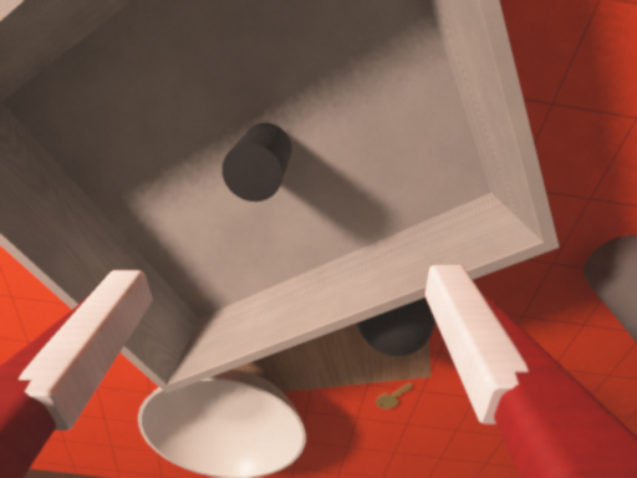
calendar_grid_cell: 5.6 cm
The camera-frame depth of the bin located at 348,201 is 24.2 cm.
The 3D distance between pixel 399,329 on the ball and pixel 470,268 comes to 6.7 cm.
